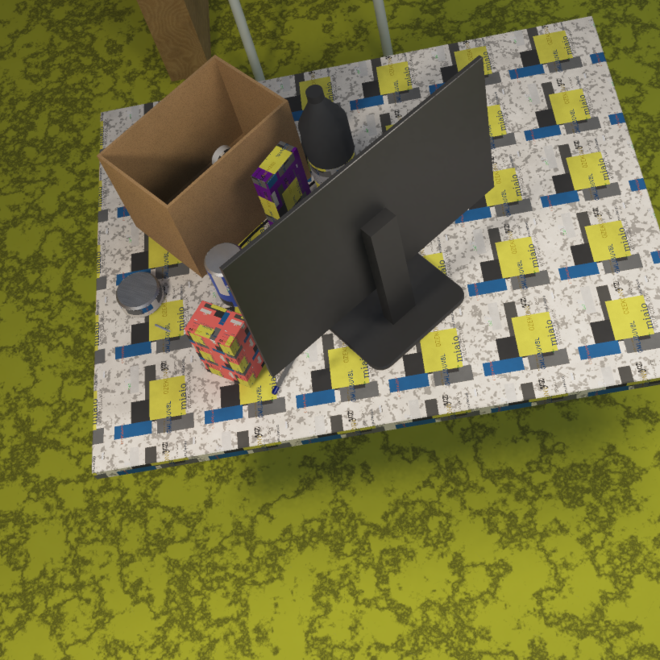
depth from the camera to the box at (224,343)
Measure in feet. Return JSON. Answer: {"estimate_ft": 6}
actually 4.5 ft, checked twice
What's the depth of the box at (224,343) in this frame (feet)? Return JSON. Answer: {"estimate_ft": 4.5}
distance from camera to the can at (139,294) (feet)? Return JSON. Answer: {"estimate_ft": 5.1}
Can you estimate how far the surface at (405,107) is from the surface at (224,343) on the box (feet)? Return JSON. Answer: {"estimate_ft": 1.7}
